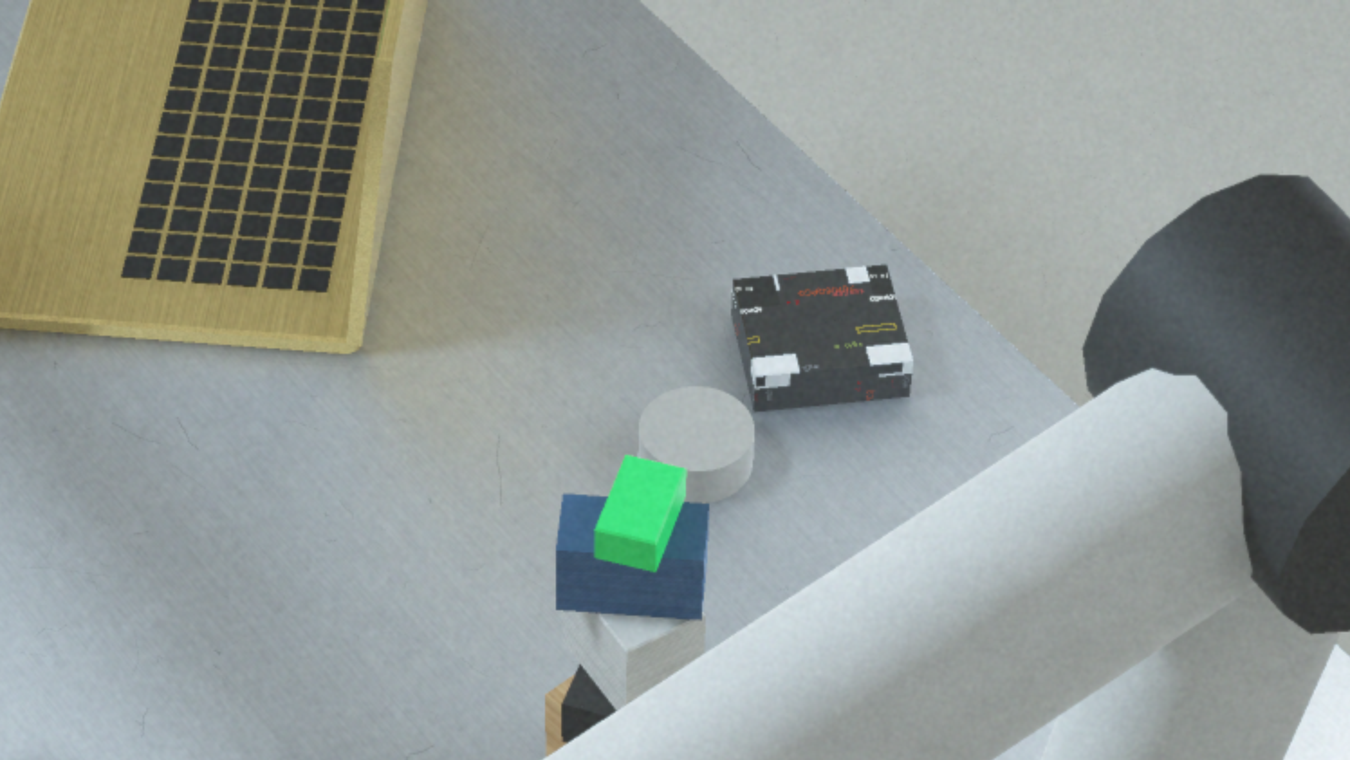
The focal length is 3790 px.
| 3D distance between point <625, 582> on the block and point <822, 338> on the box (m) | 0.33 |
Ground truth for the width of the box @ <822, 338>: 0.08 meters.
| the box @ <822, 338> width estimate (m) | 0.08 |
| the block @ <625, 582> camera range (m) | 1.55 |
